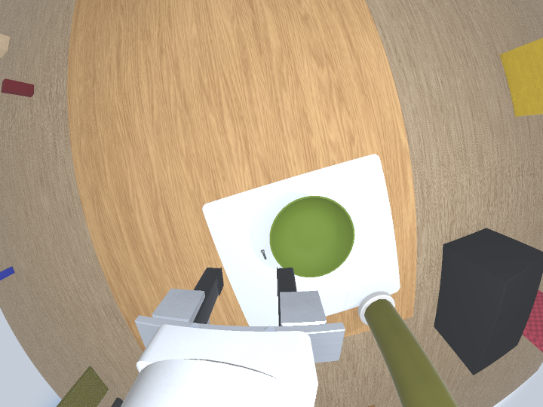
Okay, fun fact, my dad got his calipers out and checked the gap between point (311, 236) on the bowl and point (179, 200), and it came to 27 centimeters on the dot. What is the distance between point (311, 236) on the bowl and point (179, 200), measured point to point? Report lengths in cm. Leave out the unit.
27
